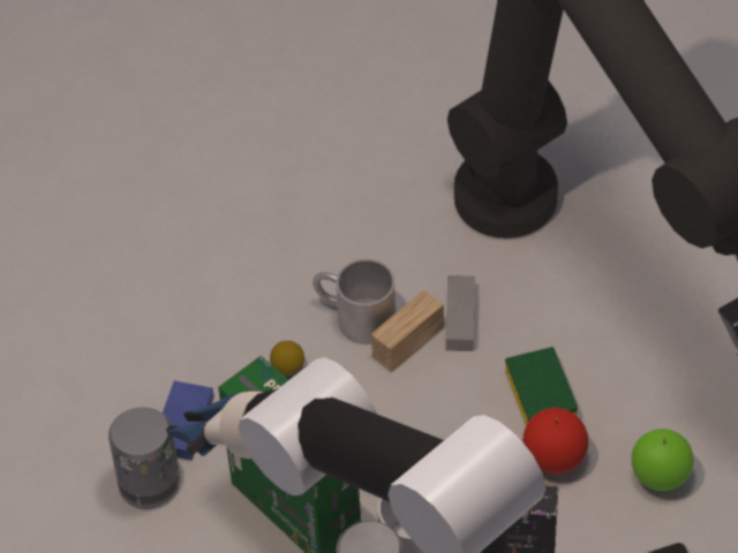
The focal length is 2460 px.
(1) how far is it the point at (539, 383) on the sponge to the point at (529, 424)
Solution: Roughly 0.09 meters
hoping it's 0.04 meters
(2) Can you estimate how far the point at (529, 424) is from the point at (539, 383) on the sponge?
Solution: Roughly 0.09 meters
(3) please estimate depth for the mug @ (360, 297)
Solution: Roughly 3.07 meters
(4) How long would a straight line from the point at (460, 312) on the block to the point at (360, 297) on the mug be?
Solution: Roughly 0.13 meters
